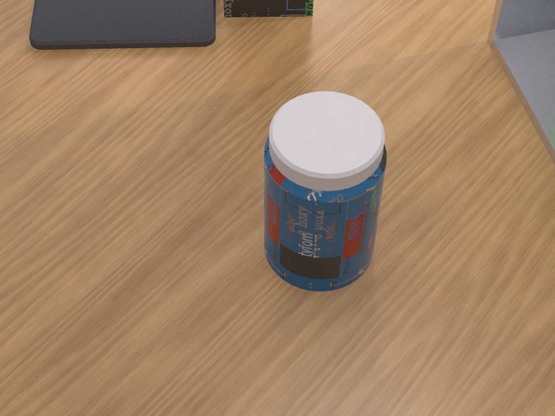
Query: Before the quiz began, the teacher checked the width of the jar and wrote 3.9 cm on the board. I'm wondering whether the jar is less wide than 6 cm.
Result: Yep
